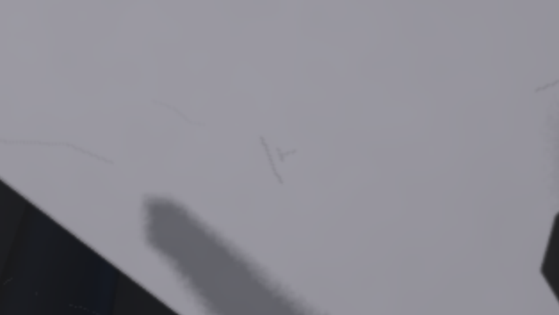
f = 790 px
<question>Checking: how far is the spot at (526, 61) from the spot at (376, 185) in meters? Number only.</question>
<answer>0.035</answer>
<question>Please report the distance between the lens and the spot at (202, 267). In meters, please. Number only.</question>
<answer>0.162</answer>
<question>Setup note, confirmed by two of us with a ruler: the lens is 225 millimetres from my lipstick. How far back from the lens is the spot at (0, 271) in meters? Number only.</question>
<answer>0.478</answer>
